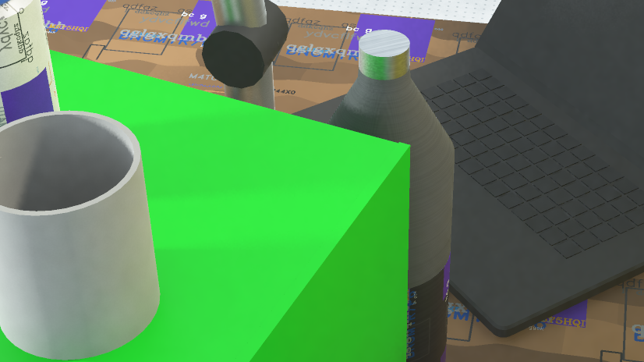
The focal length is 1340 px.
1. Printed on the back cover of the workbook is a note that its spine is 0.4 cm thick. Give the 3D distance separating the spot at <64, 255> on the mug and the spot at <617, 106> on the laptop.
about 73.2 cm
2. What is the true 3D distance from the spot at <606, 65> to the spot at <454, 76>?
about 15.2 cm
